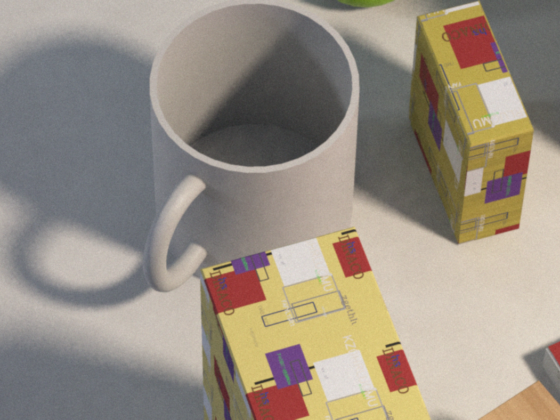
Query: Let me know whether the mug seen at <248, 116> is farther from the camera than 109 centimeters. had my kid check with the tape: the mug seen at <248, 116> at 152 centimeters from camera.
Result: yes
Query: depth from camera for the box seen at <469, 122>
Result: approximately 142 centimeters
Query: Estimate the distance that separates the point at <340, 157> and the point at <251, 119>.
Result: approximately 12 centimeters
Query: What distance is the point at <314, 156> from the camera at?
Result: approximately 139 centimeters
